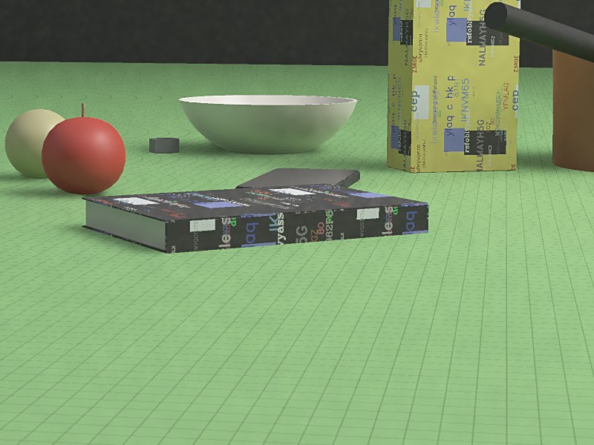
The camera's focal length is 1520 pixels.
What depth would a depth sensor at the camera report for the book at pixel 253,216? 88.1cm, roughly.
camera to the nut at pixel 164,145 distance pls Approximately 147.3cm.
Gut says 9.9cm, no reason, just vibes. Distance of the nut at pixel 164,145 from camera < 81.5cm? No.
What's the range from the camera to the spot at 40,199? That's 110cm.
